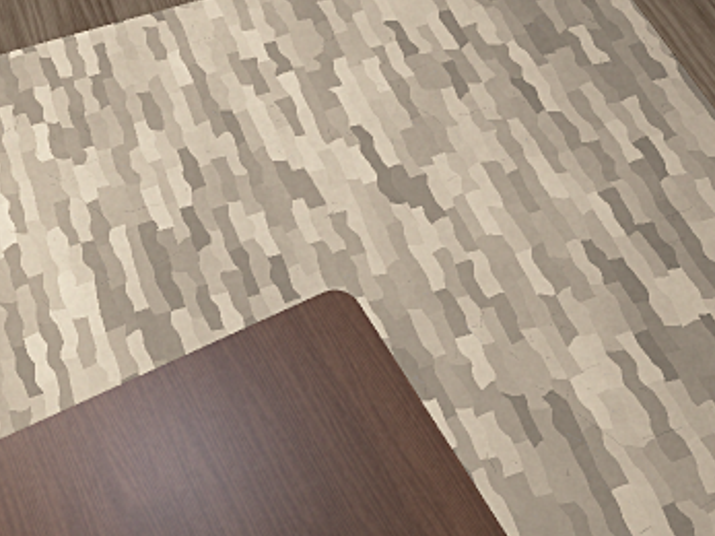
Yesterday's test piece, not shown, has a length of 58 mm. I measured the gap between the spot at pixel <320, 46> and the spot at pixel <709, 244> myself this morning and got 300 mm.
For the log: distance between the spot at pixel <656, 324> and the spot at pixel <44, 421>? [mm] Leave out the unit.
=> 393
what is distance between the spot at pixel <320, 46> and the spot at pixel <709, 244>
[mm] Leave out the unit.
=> 300
